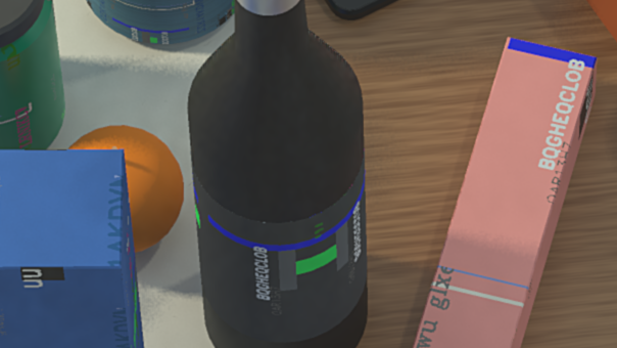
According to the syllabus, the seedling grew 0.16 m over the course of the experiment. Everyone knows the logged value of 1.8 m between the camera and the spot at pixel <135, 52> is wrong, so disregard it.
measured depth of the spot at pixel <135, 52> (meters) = 2.46
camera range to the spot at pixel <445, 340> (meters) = 2.34
